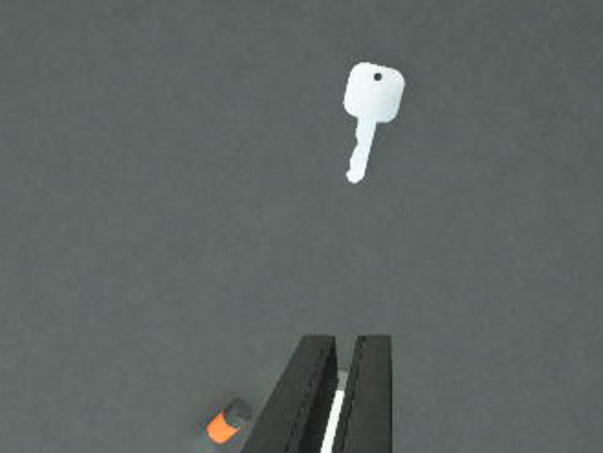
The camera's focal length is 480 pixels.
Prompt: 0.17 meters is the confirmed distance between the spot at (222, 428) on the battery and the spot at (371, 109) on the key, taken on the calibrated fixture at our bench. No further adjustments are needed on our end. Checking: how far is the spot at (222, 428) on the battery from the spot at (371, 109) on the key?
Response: I get 0.17 meters.

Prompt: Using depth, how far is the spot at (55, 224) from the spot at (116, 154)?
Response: I get 0.056 meters.

